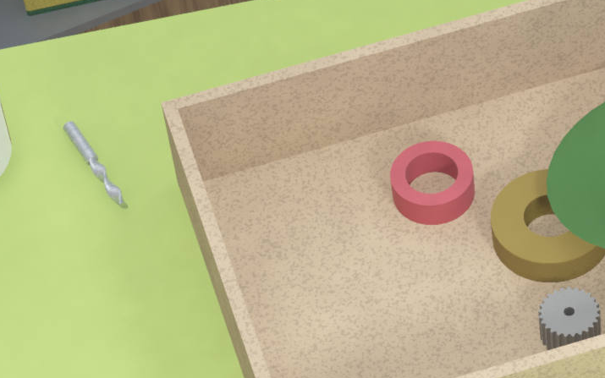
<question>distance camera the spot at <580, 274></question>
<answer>191 cm</answer>
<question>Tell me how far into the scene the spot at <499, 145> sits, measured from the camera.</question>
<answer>198 cm</answer>
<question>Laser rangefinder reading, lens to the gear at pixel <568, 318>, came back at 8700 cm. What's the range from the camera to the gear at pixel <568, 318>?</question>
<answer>I think there's been a mix-up: it looks like 186 cm, not 8700 cm.</answer>
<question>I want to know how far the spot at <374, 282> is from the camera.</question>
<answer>192 cm</answer>
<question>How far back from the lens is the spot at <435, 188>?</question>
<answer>196 cm</answer>
